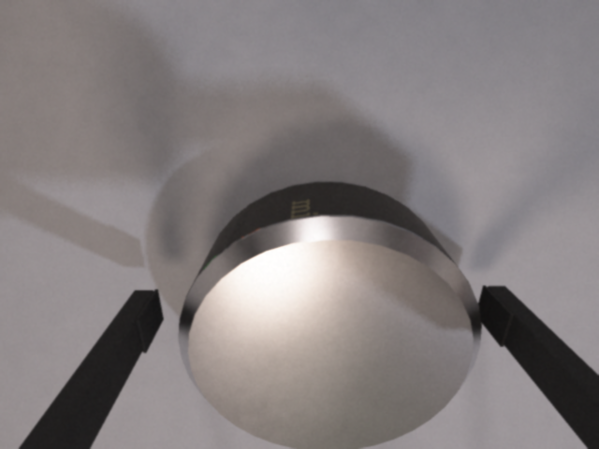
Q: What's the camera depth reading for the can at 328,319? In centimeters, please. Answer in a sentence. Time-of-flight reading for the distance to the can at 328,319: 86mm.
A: The camera is 8.6 centimetres from the can at 328,319.
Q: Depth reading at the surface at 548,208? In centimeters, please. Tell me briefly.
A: 11 centimetres.
